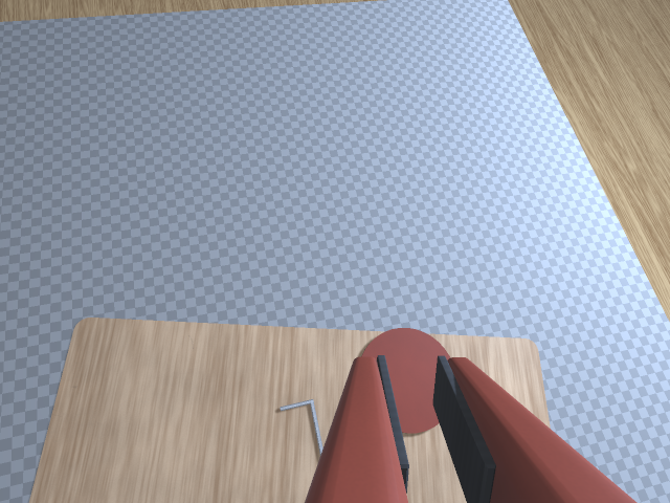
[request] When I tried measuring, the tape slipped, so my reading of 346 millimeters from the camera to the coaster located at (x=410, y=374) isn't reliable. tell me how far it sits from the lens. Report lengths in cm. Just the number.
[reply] 39
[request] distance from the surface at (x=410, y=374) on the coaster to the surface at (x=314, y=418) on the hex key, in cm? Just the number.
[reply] 9.6
